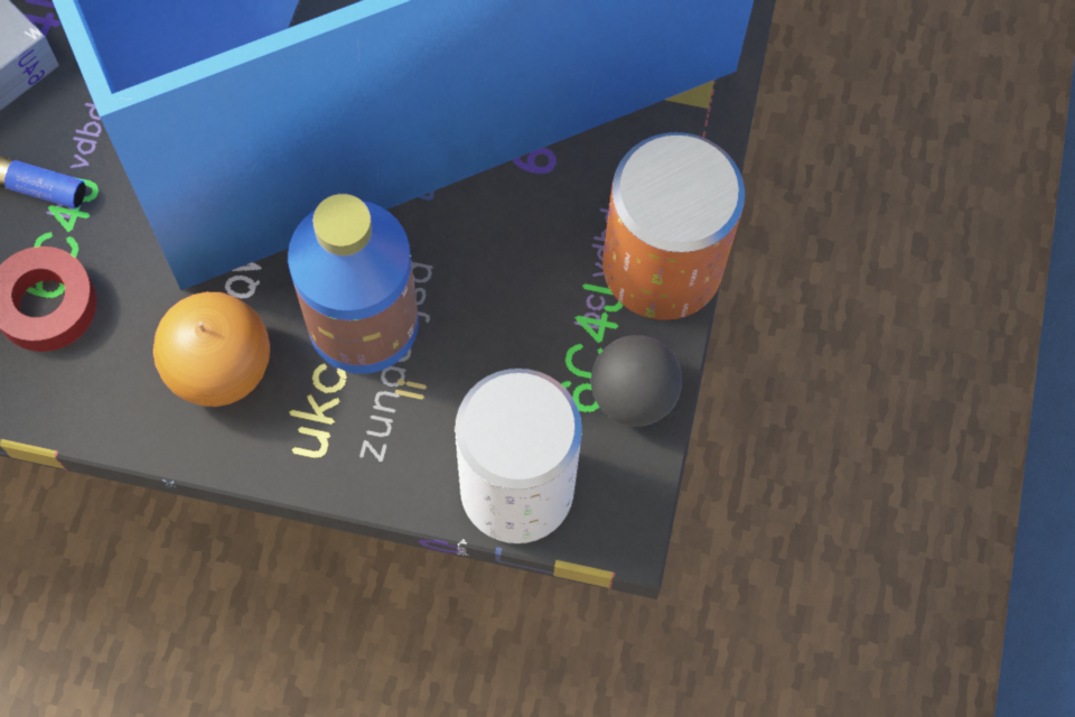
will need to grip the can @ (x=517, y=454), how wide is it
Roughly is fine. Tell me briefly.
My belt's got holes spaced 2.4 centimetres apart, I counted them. The can @ (x=517, y=454): about 6 centimetres.
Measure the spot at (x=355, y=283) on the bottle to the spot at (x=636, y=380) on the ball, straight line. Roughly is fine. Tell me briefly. I get 17 centimetres.
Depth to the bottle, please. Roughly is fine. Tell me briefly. Roughly 91 centimetres.
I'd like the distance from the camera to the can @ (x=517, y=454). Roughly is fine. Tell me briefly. Estimated at 87 centimetres.
